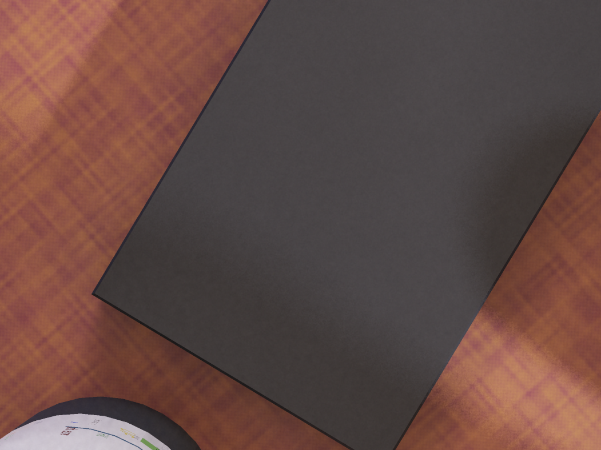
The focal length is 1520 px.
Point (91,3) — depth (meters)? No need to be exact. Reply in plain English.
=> Somewhere near 0.46 meters.
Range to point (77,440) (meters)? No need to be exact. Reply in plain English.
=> Looks like 0.38 meters.
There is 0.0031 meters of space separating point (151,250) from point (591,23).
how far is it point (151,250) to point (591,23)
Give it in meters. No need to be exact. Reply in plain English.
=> That 0.0031 meters doesn't fit this picture. I'd estimate 0.14 meters.
